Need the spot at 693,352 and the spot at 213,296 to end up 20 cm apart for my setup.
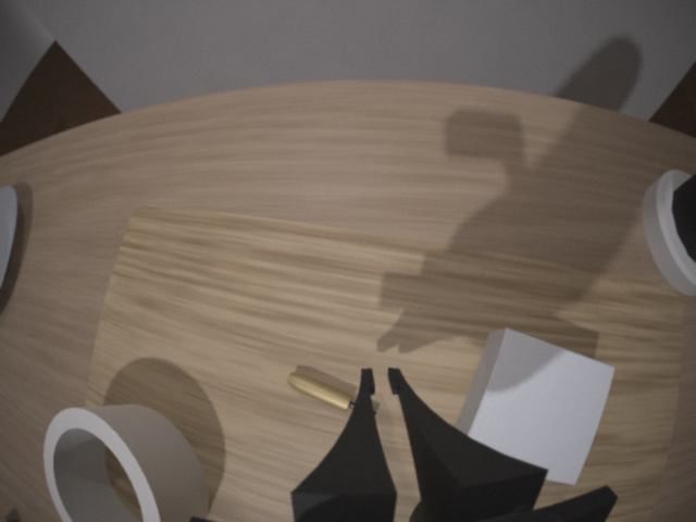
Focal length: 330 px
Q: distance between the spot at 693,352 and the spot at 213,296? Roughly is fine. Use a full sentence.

The direct distance between the spot at 693,352 and the spot at 213,296 works out to 32 cm.

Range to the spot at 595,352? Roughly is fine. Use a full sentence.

The distance between the lens and the spot at 595,352 is 15 cm.

